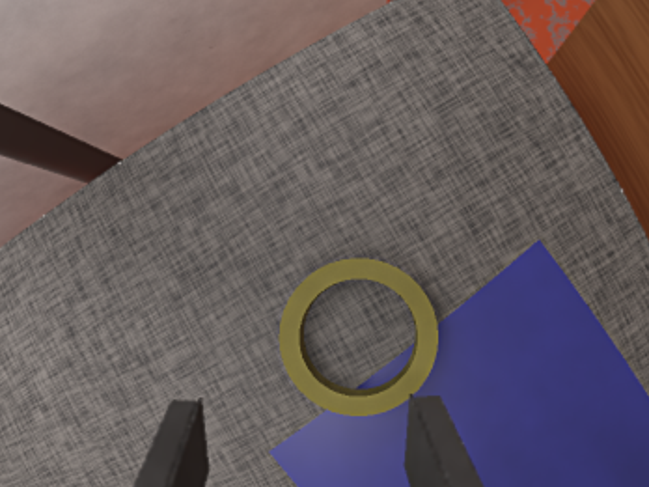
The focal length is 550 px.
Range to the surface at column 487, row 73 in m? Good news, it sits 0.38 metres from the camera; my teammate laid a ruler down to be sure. 0.38 metres
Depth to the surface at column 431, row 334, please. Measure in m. roughly 0.35 metres
